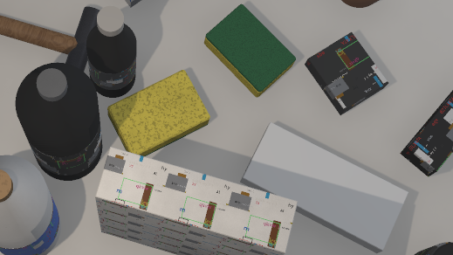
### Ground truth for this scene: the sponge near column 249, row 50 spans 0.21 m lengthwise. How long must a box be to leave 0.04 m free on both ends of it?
That would be 0.29 m.

